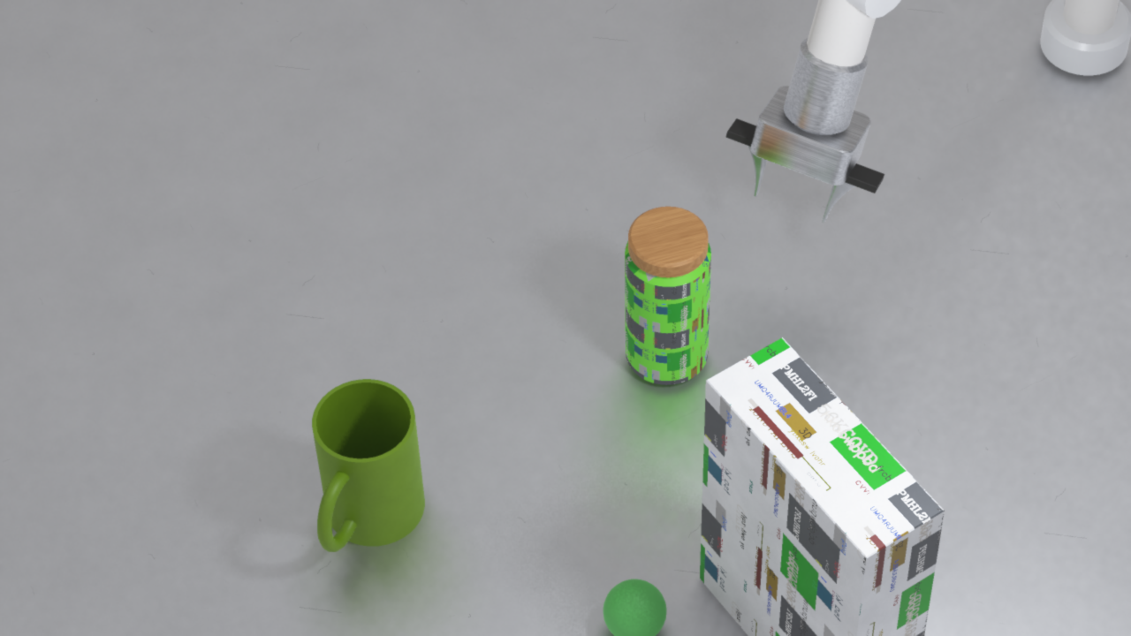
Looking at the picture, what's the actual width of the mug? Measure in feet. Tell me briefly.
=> Something like 0.2ft.
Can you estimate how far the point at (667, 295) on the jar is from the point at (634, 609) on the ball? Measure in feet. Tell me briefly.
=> About 0.7ft, straight-line.
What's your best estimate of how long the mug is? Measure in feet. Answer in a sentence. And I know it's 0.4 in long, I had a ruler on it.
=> It looks closer to 0.4ft, so I'd double-check that 0.4 in.
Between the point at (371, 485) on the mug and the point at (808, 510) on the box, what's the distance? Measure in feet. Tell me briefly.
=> approx 1.1ft
